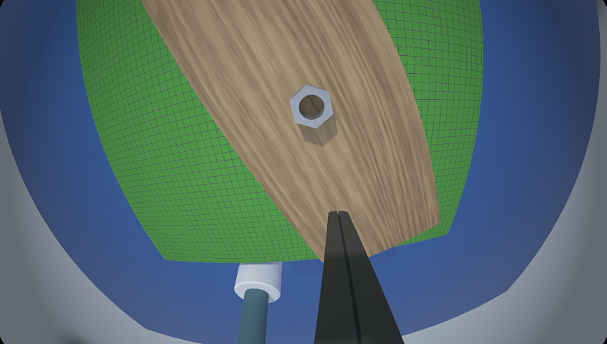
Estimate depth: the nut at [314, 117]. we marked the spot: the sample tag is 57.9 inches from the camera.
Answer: 8.3 inches.
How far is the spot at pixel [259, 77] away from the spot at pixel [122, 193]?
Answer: 72.1 inches.
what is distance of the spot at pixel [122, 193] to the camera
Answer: 51.5 inches.
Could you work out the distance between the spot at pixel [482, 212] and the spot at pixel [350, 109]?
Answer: 82.7 inches.
